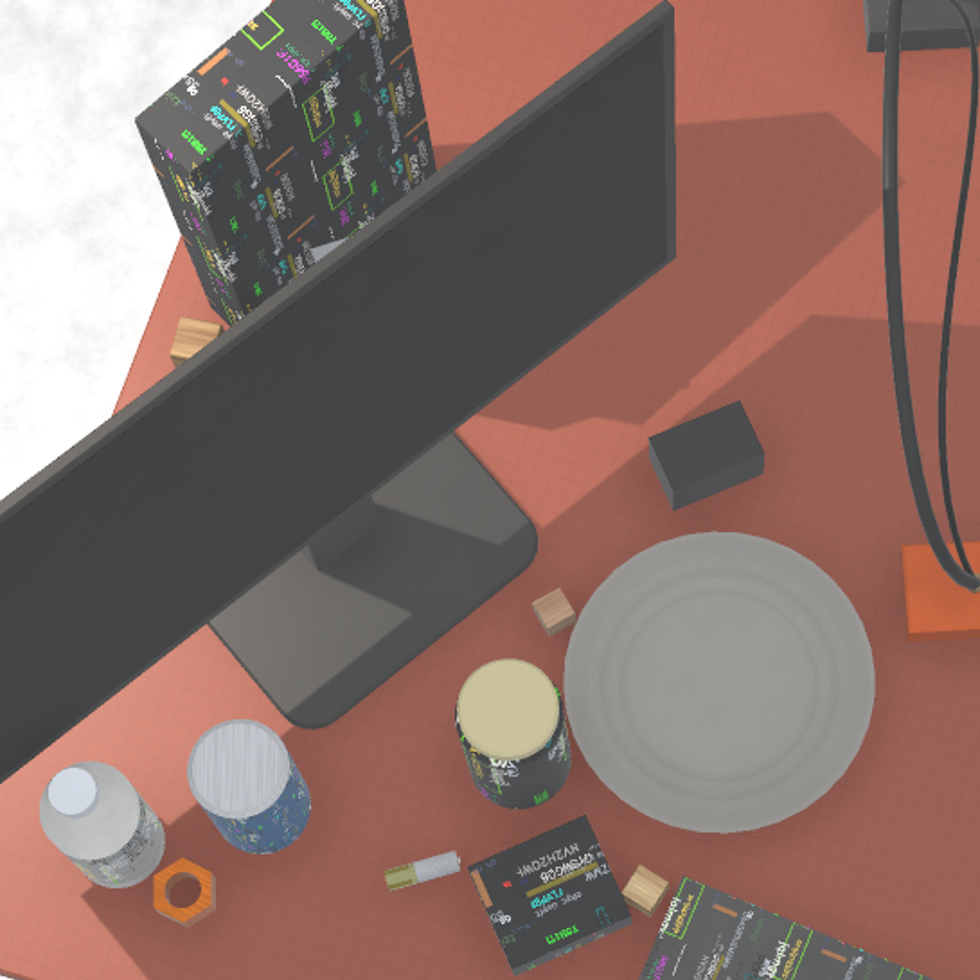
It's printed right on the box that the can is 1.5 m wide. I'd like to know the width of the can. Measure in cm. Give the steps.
1.5 m can't be right, so I'll go by the picture.
Distance ≈ 187.5 cm
Endpoints: (208, 814), (290, 759)
Apparent size = √((290 − 208)² + (814 − 759)²) = 99 px
Focal length ≈ 2910 px
Physical size = distance × apparent size / focal length = 187.5 × 99 / 2910 = 6.4 cm
